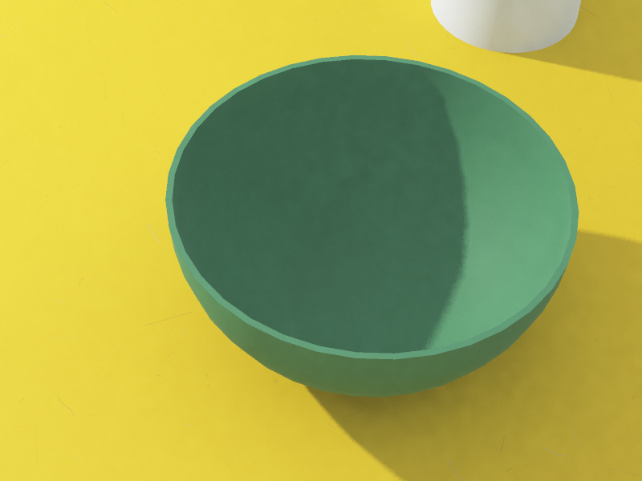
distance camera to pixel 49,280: 695 mm
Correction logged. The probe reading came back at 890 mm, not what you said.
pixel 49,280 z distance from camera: 890 mm
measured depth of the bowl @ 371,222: 919 mm
